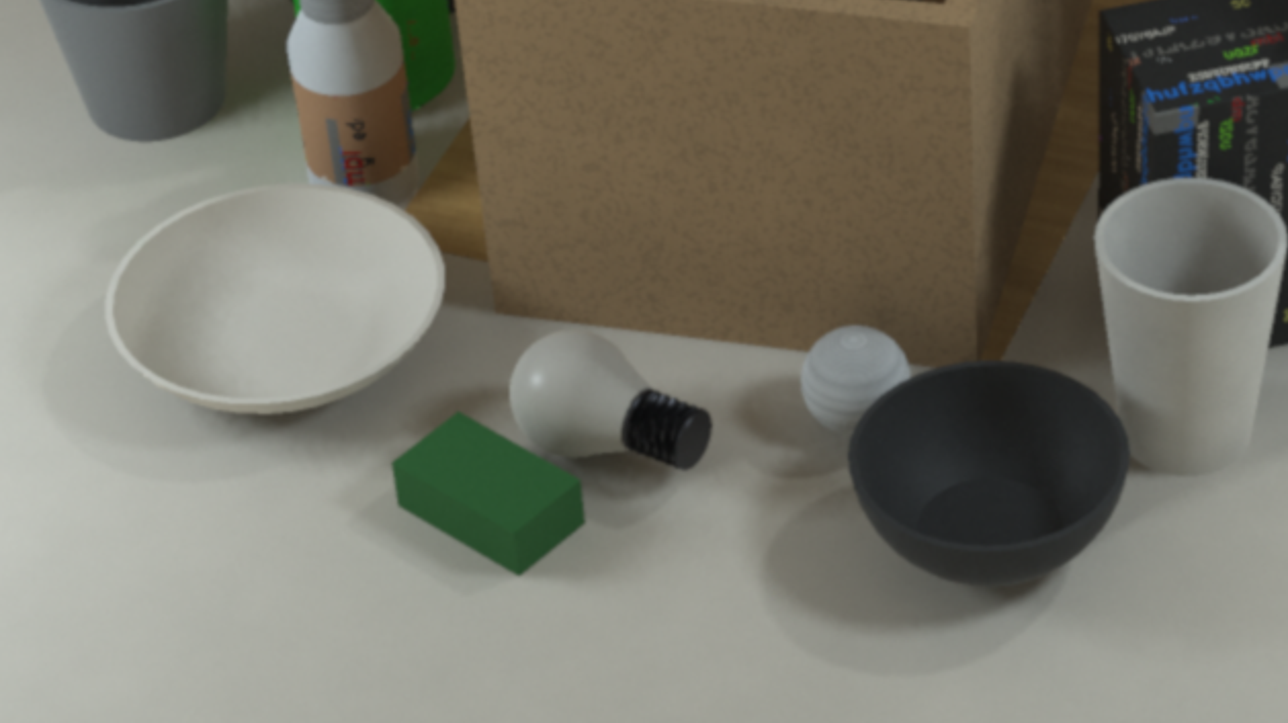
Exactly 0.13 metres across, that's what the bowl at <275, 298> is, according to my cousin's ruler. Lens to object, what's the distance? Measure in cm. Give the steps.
Real size = 13.0 cm (given)
Edge pixels: (107, 299), (439, 299)
Apparent size = 439 - 107 = 332 px
Focal length ≈ 4170 px
Depth = focal length × real size / apparent size = 4170 × 13.0 / 332 = 163.3 cm
